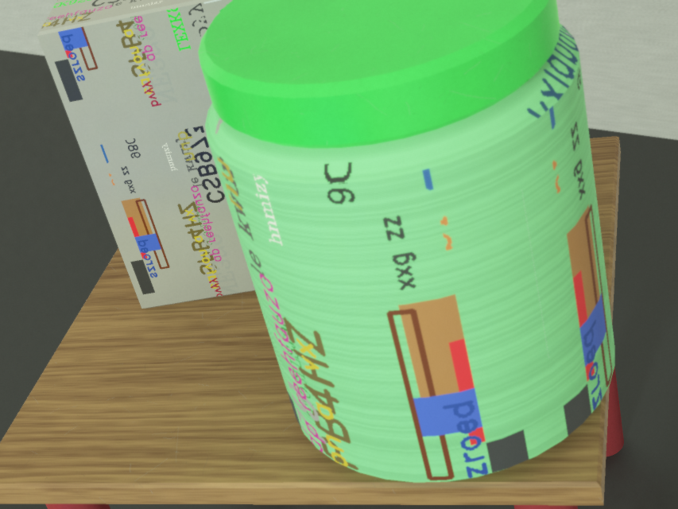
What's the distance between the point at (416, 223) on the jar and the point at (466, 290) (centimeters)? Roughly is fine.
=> Around 2 cm
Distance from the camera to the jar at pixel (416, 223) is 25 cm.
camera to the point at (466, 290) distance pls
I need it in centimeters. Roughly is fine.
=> Around 26 cm
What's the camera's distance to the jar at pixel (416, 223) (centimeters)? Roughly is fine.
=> 25 cm
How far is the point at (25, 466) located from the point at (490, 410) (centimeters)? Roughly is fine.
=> Around 14 cm
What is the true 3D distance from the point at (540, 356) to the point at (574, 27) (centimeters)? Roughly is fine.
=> Around 241 cm
